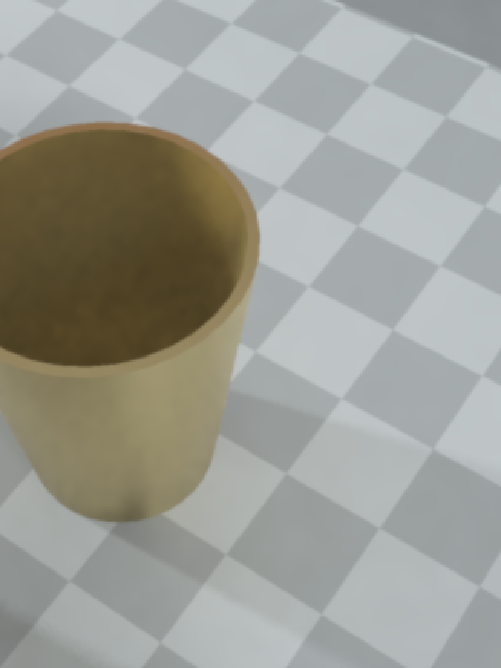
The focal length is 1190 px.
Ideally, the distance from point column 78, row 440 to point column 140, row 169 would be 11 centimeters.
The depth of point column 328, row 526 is 35.8 centimeters.
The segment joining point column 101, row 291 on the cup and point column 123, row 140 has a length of 5.8 centimeters.
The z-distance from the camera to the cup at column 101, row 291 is 36.2 centimeters.
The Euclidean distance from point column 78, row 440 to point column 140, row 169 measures 7.7 centimeters.
